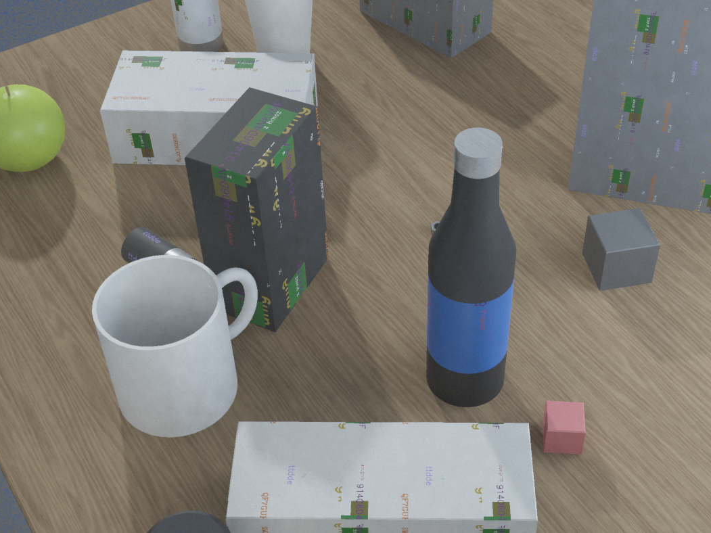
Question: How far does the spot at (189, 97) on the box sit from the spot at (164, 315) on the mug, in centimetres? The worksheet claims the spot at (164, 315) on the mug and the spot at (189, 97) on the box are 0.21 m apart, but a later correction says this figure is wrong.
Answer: 24.5 centimetres

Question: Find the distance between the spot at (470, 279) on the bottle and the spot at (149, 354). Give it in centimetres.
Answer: 22.4 centimetres

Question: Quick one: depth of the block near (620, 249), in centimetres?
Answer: 89.7 centimetres

